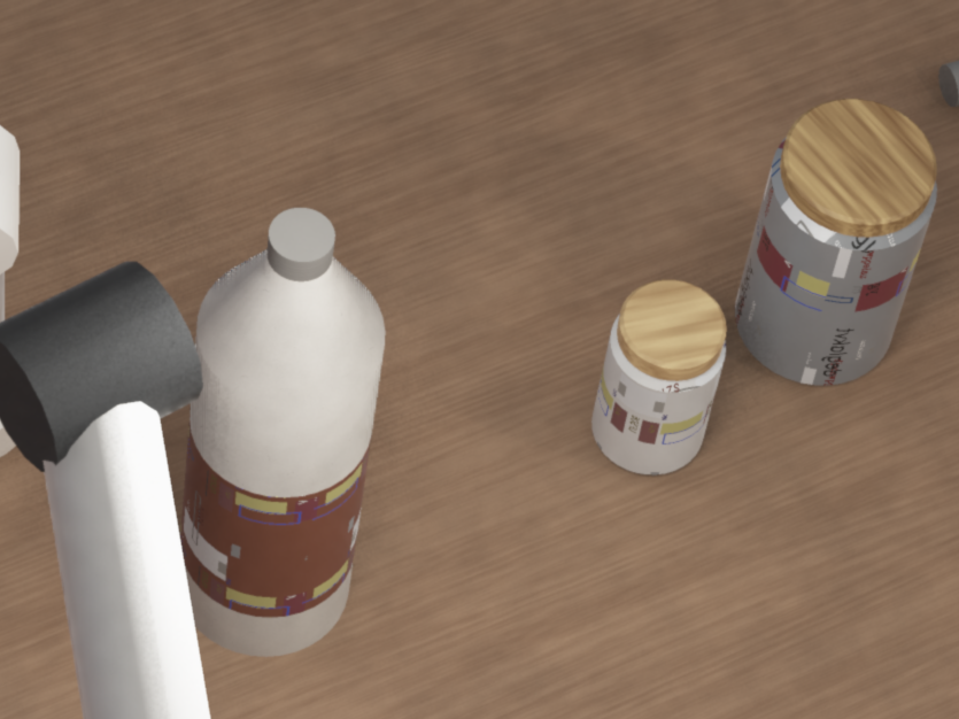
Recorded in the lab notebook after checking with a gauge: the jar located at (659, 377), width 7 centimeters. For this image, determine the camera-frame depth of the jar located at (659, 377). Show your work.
True span = 7.0 cm (your figure)
Opposite edges: (604, 364), (715, 389)
Apparent span = √((715 - 604)² + (389 - 364)²) = 114 px
Focal length ≈ 4270 px
Depth = focal length · true span / apparent span = 4270 · 7.0 / 114 = 262.2 cm
